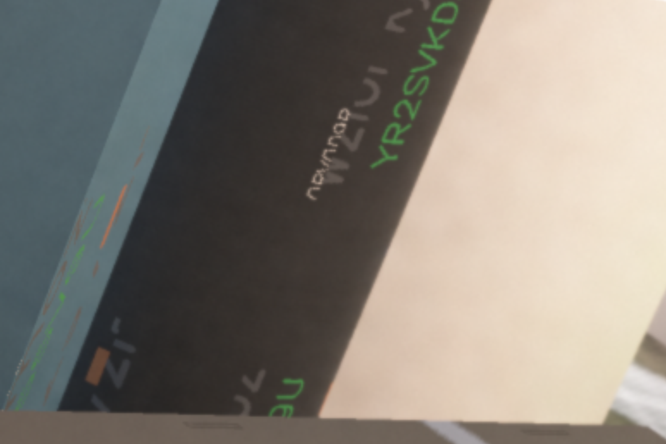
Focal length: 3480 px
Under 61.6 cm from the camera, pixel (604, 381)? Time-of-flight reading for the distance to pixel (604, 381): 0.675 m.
Nope.

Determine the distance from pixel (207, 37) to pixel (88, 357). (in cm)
5.3 cm.

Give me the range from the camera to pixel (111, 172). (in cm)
44.9 cm.

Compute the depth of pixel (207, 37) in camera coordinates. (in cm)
51.1 cm.

